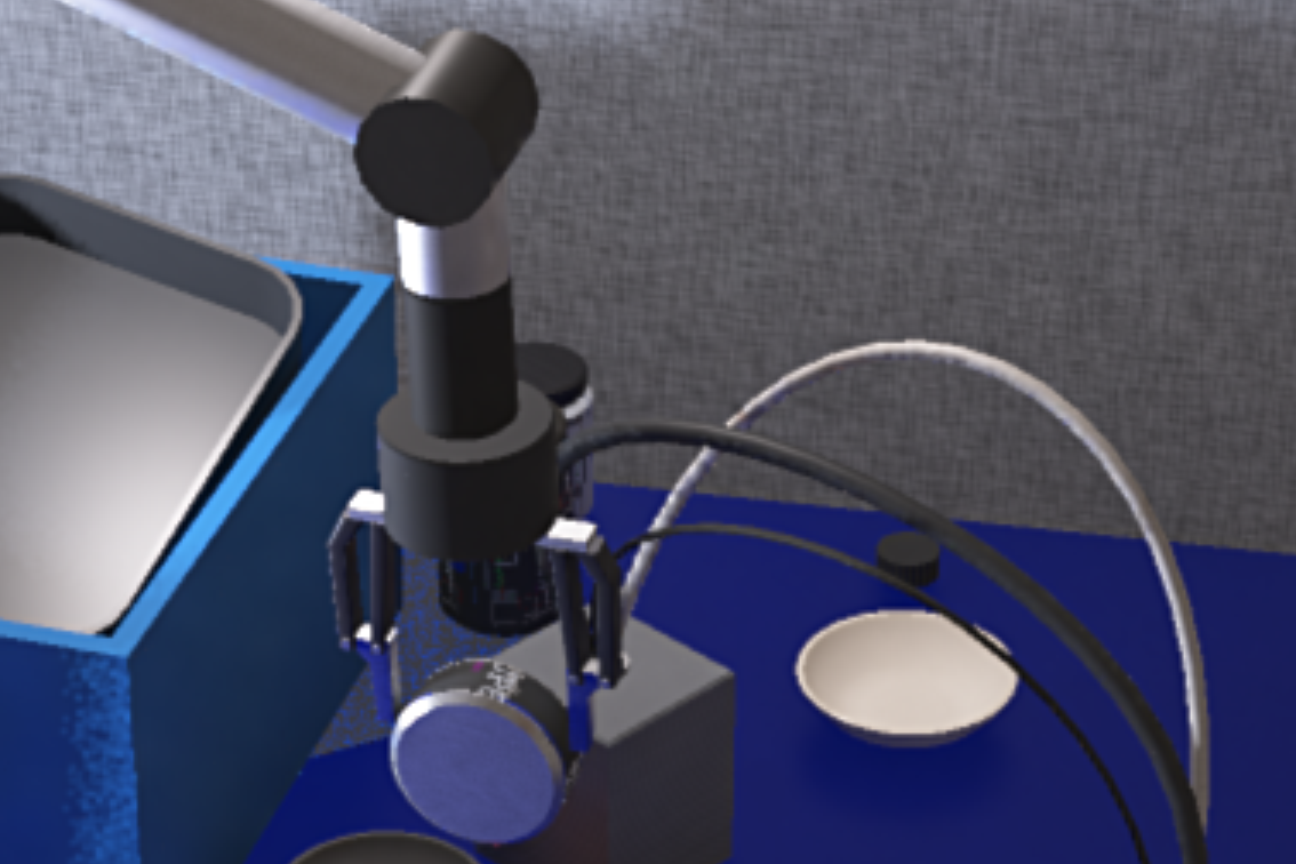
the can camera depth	2.08 meters
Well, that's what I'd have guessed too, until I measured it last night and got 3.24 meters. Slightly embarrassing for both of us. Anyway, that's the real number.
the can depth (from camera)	3.24 meters
